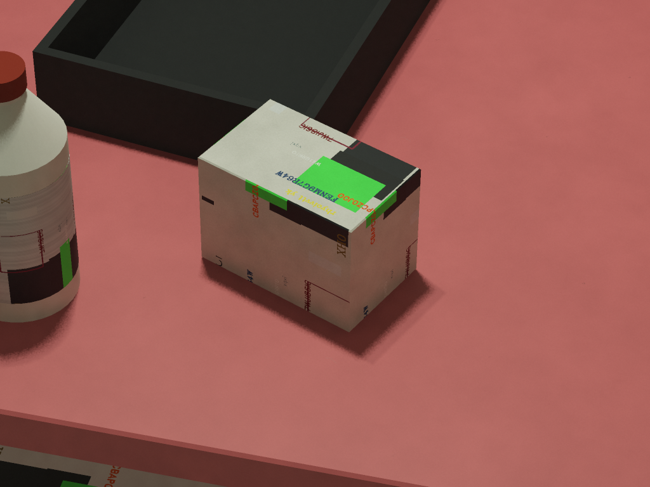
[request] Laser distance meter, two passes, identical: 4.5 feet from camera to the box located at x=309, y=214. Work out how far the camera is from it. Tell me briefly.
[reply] The camera is 4.5 feet from the box located at x=309, y=214.
